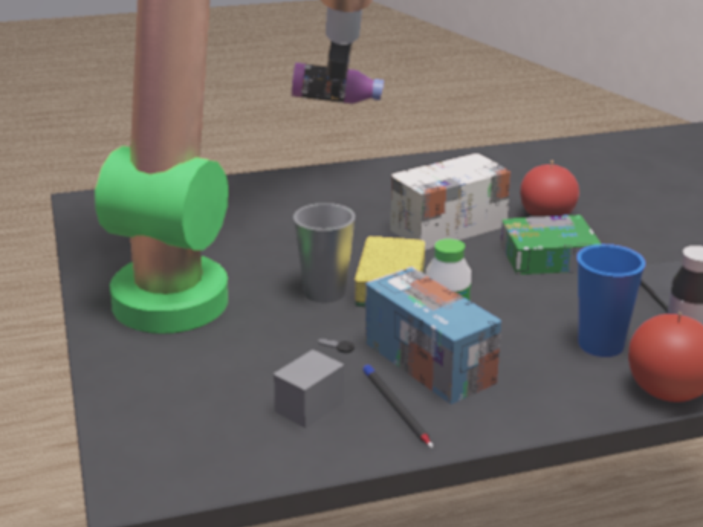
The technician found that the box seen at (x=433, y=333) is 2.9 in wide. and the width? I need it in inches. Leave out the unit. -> 2.9
